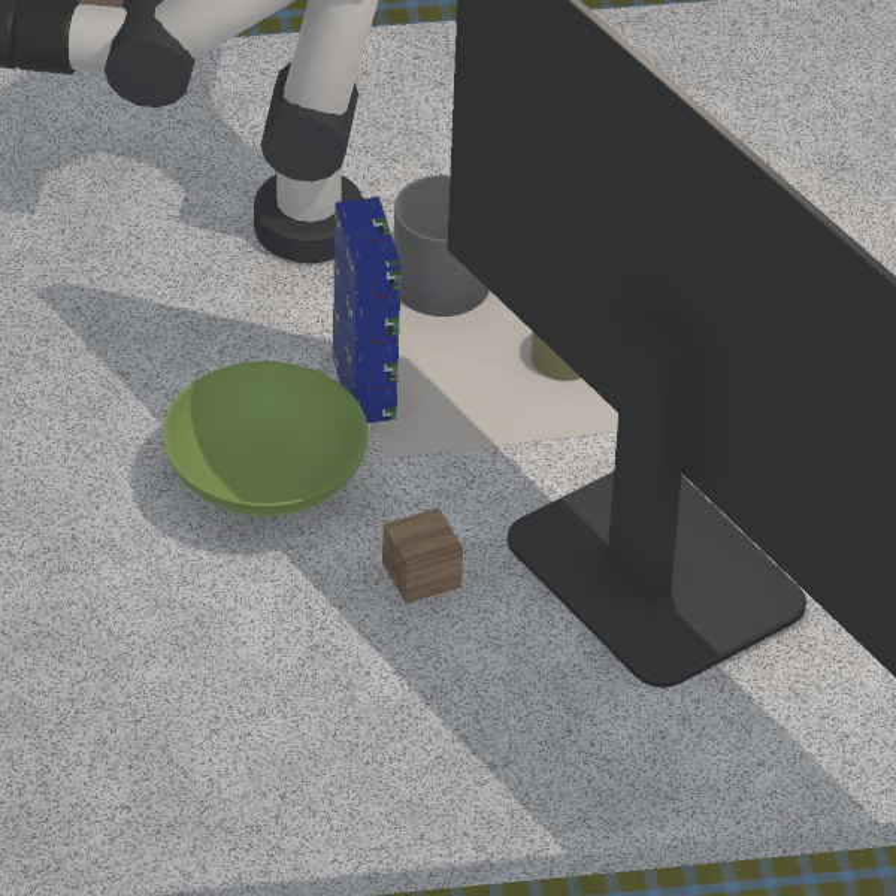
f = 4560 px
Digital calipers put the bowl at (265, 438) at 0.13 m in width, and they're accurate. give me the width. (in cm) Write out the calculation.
Physical span: about 13.0 cm (as stated)
Answer: 13.0 cm
